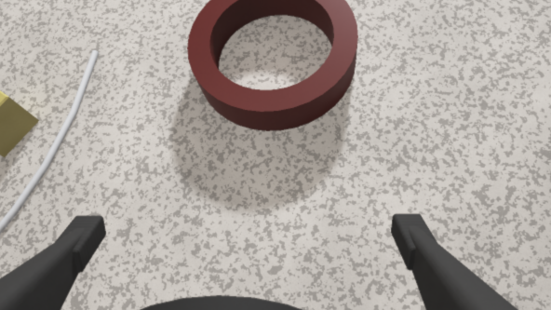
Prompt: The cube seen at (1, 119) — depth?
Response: 26cm

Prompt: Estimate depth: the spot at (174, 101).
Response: 27.9cm

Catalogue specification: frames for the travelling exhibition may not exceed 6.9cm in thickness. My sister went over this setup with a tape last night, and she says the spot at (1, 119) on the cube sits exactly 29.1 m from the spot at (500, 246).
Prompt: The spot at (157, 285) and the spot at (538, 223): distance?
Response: 20.2cm

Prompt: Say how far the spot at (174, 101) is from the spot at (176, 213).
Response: 7.6cm

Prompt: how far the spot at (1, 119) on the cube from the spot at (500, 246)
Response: That 29.1 m doesn't fit this picture. I'd estimate 29.1cm.

